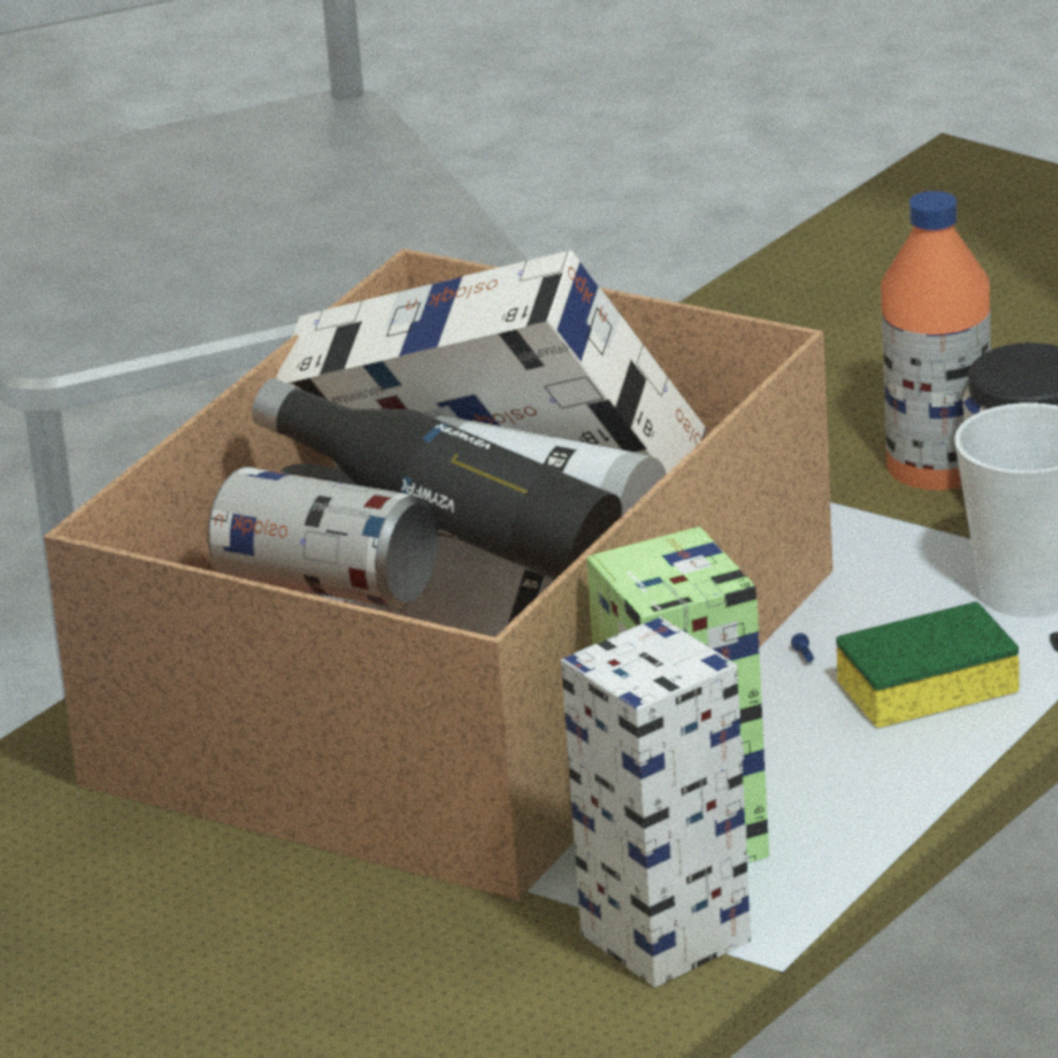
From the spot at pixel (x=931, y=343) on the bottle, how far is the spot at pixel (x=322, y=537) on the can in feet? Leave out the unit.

1.6

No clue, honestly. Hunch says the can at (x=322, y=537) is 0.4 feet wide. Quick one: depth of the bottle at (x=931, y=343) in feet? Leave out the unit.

9.9

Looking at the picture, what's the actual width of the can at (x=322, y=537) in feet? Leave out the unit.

0.2

